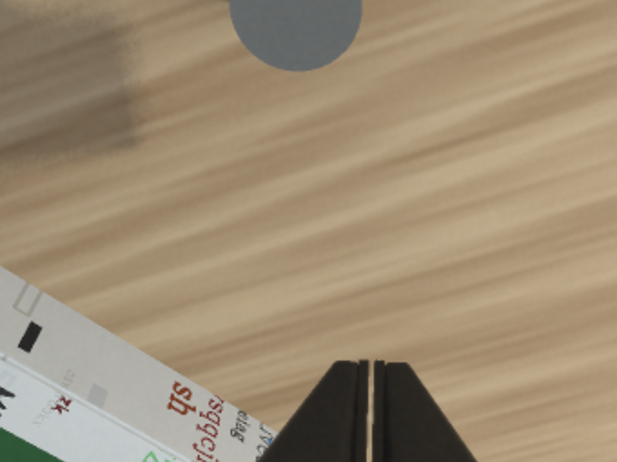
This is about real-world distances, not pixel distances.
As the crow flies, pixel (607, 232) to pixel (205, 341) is 10.7 cm.
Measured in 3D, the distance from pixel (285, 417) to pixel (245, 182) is 7.2 cm.
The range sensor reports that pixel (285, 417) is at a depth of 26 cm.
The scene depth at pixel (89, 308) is 24.6 cm.
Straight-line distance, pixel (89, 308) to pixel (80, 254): 1.6 cm.
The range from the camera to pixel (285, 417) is 26 cm.
